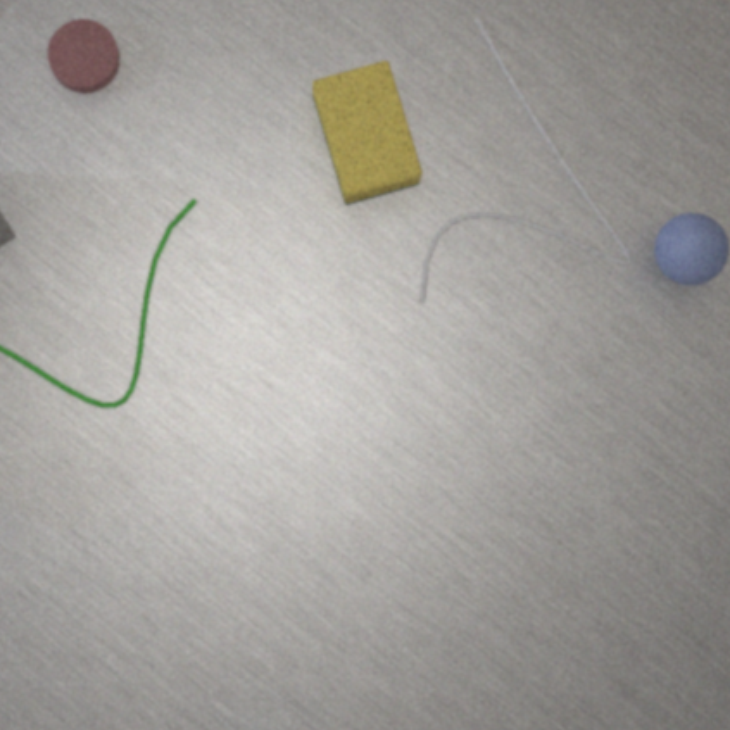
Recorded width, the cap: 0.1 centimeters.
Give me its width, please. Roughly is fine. It looks closer to 5 centimeters, so I'd double-check that 0.1 centimeters.
